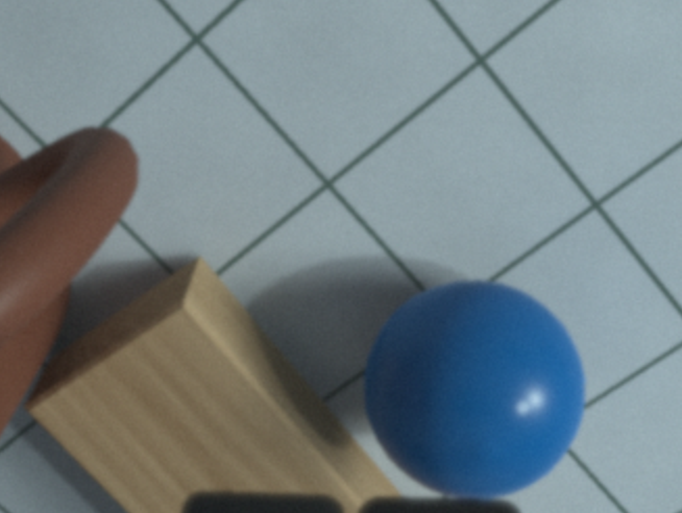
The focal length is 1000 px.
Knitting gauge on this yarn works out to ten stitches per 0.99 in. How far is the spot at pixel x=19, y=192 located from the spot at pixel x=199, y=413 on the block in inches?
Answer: The Euclidean distance from the spot at pixel x=199, y=413 on the block to the spot at pixel x=19, y=192 measures 2.1 in.
